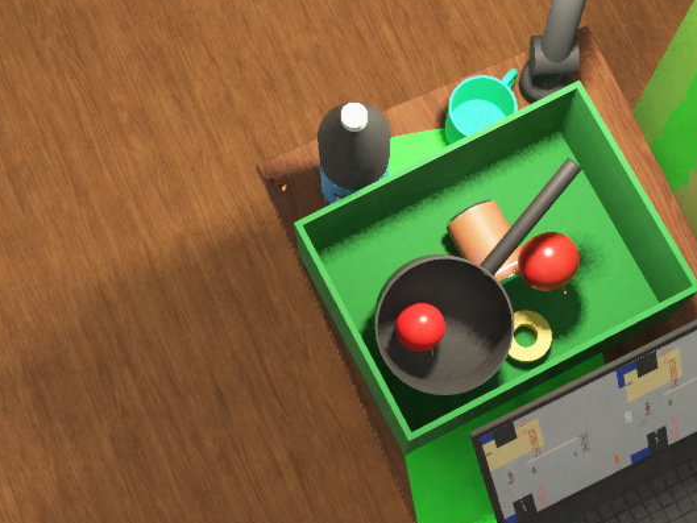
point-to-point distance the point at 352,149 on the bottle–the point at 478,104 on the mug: 35 cm
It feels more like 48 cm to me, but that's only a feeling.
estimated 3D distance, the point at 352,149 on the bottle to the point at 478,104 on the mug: 35 cm
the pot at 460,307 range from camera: 186 cm
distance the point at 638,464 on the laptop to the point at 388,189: 48 cm
